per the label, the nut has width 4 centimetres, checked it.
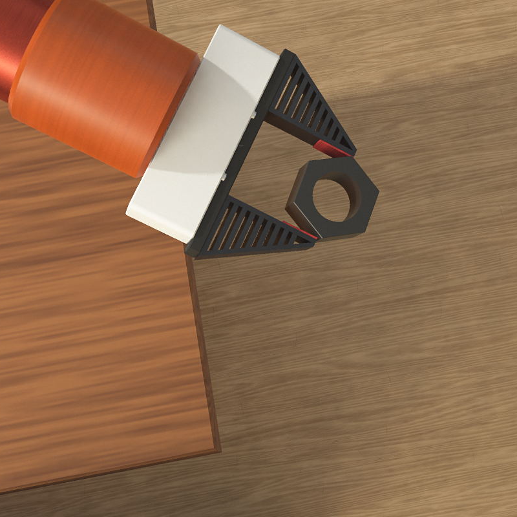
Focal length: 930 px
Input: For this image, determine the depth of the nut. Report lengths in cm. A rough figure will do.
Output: 44
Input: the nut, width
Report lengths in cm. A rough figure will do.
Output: 4
